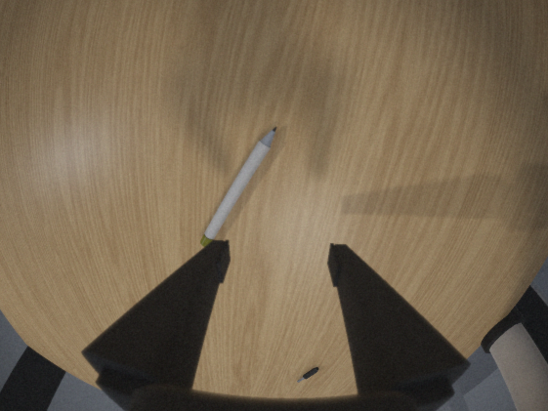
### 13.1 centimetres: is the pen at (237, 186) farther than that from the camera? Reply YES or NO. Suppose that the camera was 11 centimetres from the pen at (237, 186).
NO

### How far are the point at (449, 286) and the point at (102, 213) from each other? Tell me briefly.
Straight line: 24.9 centimetres.

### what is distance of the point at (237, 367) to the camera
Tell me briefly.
The camera is 19.3 centimetres from the point at (237, 367).

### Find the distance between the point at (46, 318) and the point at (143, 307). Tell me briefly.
It comes to 36.6 centimetres.

